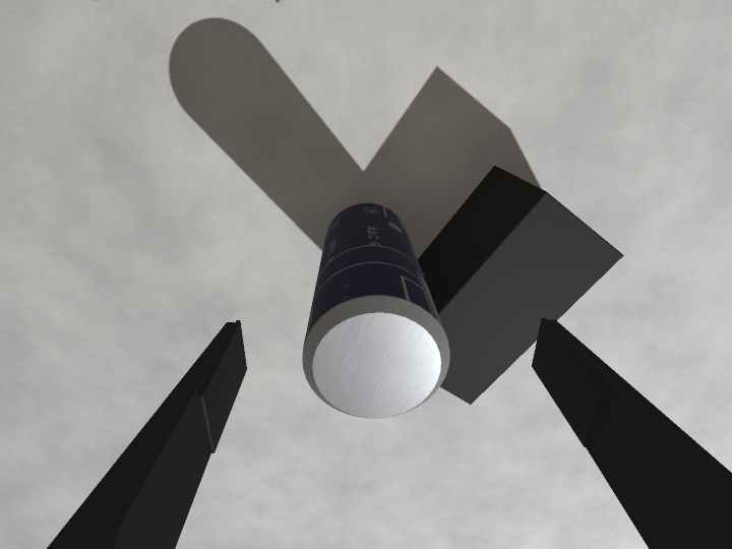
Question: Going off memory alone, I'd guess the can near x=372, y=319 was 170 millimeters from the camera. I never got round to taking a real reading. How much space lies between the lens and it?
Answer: Close to 133 millimeters.

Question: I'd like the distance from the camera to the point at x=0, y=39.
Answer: I'd estimate 212 millimeters.

